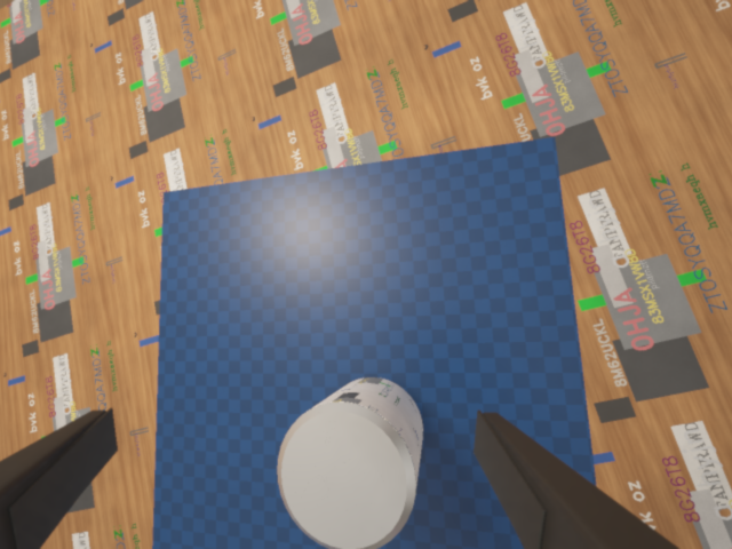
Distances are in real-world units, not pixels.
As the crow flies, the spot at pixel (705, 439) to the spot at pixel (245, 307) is 13.4 inches.
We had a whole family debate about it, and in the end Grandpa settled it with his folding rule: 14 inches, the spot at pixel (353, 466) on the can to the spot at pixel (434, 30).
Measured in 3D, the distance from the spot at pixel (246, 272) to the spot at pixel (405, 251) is 5.8 inches.
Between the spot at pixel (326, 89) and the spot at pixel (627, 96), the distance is 9.6 inches.
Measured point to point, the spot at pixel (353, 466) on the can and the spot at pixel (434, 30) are 14 inches apart.
